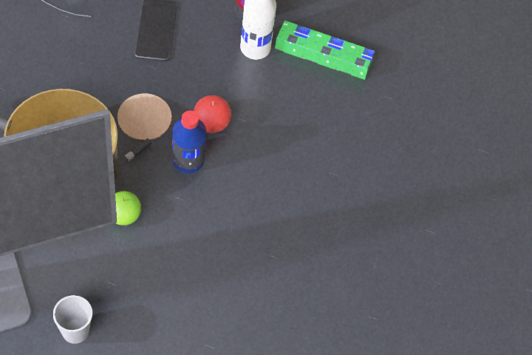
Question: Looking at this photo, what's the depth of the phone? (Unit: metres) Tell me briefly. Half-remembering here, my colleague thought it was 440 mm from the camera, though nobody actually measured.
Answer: Close to 2.47 meters.

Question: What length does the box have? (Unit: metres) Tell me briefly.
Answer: It's 0.19 meters long.

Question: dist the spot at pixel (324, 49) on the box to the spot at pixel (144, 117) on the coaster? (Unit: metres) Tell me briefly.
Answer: My estimate is 0.37 meters.

